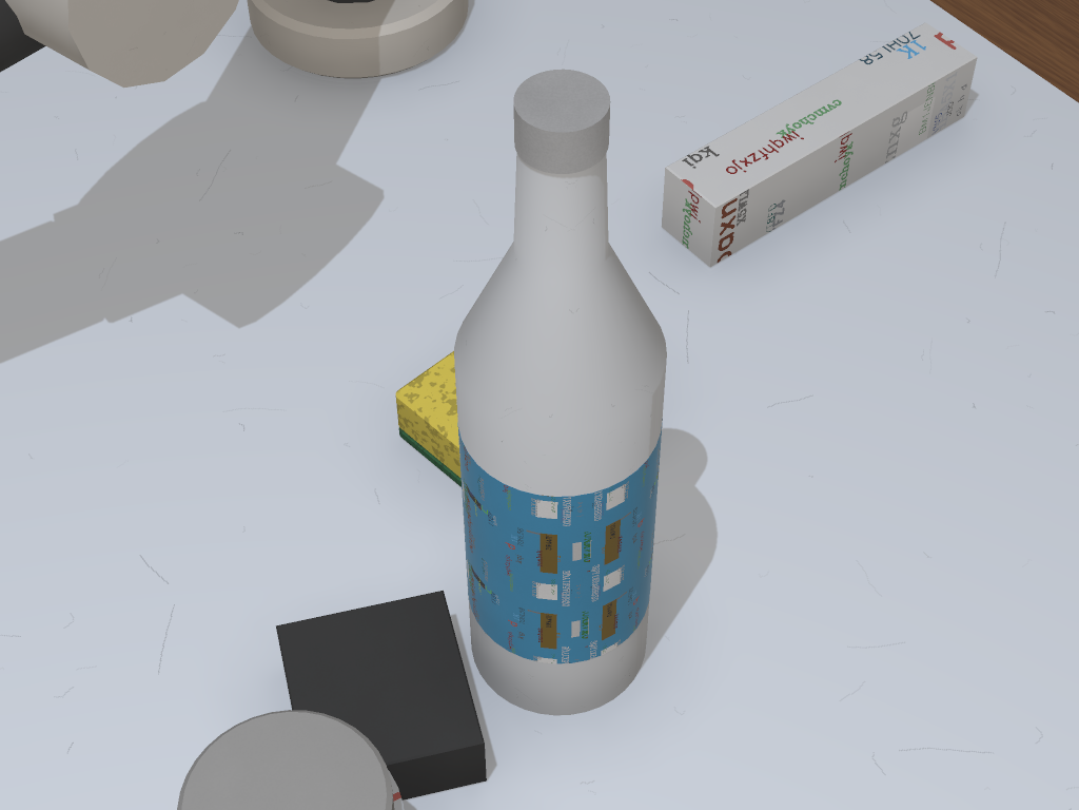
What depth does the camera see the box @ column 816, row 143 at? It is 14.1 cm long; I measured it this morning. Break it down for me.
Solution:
Real size: about 14.1 cm (as stated)
Opposite edges: (666, 230), (968, 51)
Size in the image = sqrt((968 - 666)^2 + (230 - 51)^2) = 351 px
Focal length: about 1840 px
Distance from the camera = focal length * real size / size in the image = 1840 * 14.1 / 351 = 73.9 cm
